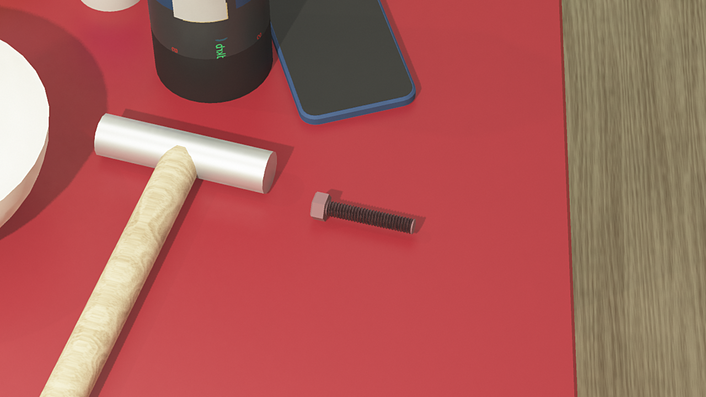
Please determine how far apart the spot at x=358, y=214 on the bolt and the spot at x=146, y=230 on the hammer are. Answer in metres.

0.13 m.

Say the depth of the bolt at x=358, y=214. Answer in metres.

1.45 m.

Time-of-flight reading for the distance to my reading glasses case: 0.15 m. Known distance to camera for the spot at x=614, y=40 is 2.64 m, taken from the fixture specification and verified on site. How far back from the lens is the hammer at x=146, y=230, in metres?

1.32 m.

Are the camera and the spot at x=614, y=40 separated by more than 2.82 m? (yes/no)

No.

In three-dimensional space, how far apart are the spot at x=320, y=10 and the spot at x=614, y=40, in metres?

1.23 m.

